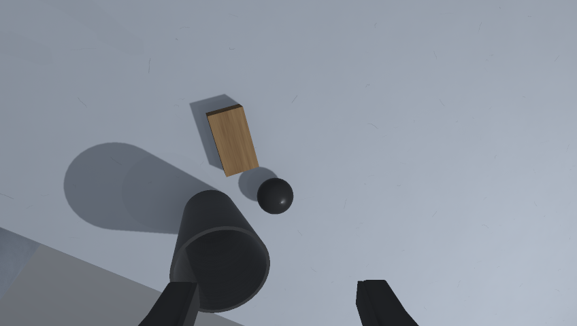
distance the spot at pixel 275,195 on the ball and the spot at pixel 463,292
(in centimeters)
roughly 39.7 cm
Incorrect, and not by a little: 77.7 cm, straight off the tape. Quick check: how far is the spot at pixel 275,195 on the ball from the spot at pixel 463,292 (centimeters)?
77.7 cm
